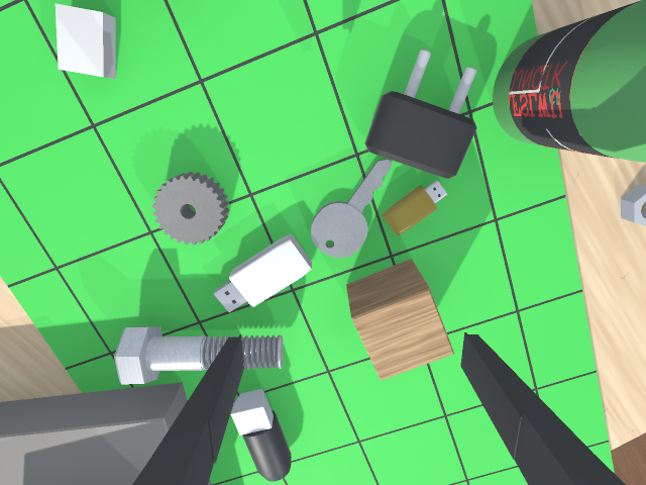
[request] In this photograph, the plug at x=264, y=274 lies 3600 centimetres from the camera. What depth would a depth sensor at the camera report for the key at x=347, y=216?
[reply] 17.5 centimetres
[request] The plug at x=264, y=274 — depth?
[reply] About 17.6 centimetres, going by the photo. Is 3600 centimetres a typo?
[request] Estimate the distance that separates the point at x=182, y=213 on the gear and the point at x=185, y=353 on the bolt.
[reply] 6.4 centimetres
